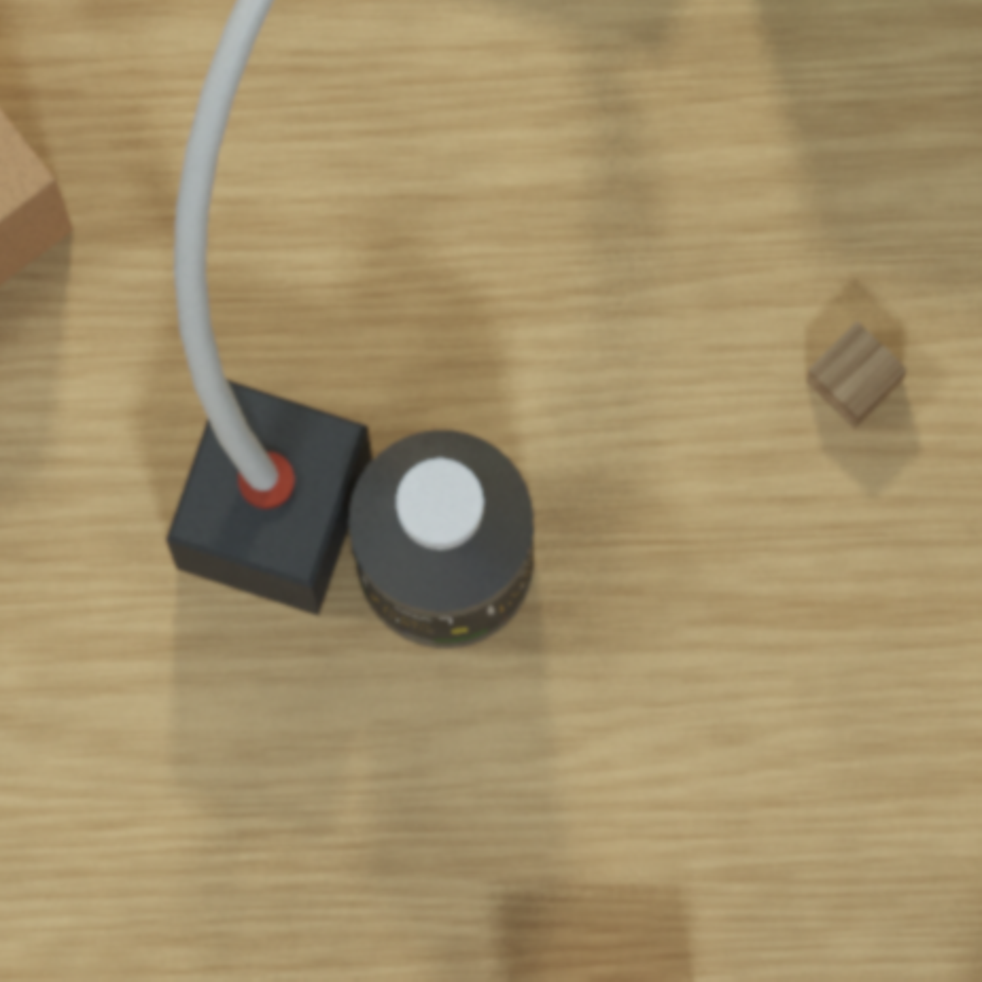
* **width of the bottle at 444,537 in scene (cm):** 7
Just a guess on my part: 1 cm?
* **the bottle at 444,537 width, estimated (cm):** 7
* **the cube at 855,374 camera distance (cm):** 242
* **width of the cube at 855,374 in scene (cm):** 3
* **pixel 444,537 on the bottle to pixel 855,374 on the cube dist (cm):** 20
